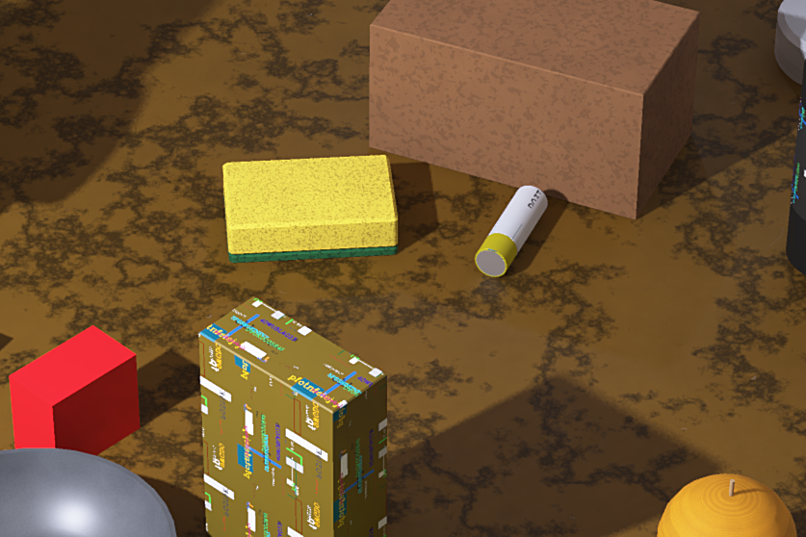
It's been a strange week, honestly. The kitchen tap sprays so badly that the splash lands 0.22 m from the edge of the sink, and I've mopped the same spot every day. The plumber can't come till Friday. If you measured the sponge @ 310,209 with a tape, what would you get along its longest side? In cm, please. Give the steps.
Distance: about 207.0 cm
Opposite edges: (225, 213), (395, 204)
Size in the image = sqrt((395 - 225)^2 + (213 - 204)^2) = 170 px
Focal length: about 3380 px
Actual size = distance * size in the image / focal length = 207.0 * 170 / 3380 = 10.4 cm
